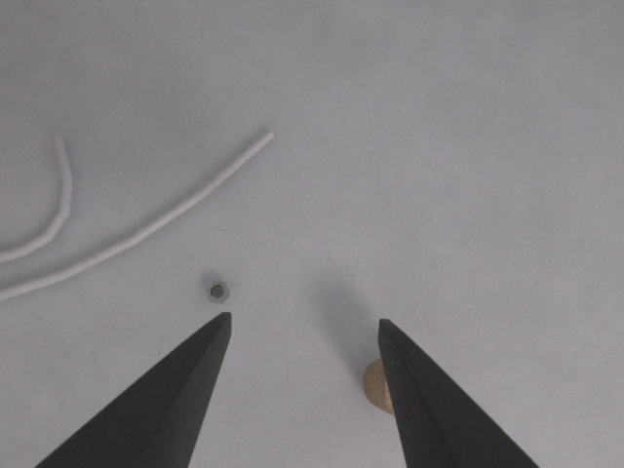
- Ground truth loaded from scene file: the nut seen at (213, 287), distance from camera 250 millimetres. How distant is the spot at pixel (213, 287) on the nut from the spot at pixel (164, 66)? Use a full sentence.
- In the real scene, the spot at pixel (213, 287) on the nut and the spot at pixel (164, 66) are separated by 175 millimetres, point to point.
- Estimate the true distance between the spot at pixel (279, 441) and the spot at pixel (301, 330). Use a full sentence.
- The segment joining the spot at pixel (279, 441) and the spot at pixel (301, 330) has a length of 66 millimetres.
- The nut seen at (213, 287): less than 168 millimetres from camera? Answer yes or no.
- no
